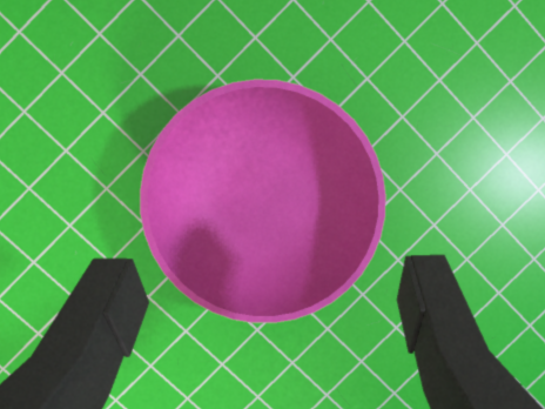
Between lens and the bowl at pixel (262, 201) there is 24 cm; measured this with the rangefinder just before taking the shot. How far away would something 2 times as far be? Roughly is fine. 48 cm
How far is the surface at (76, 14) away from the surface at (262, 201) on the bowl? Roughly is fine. 14 cm
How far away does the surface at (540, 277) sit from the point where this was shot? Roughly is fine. 24 cm
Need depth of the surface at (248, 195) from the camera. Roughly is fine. 24 cm
